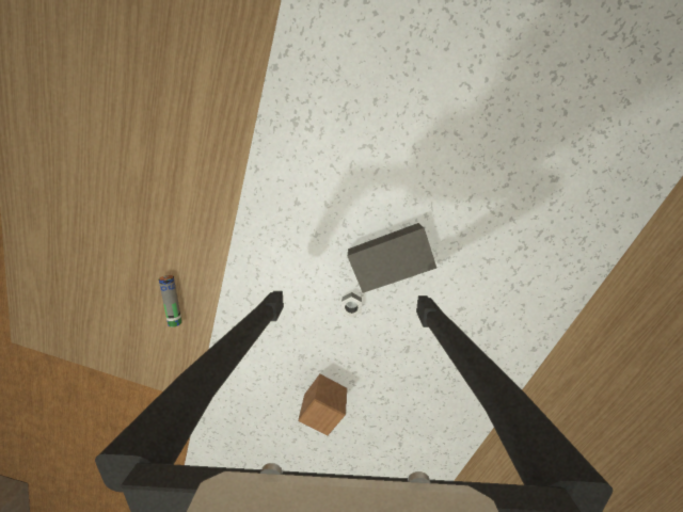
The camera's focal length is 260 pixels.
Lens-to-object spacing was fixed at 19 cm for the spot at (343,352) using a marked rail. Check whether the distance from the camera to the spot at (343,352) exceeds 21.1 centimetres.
No.

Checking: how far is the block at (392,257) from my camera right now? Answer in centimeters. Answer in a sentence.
That's 14.9 centimetres.

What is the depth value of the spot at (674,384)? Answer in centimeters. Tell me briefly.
18.2 centimetres.

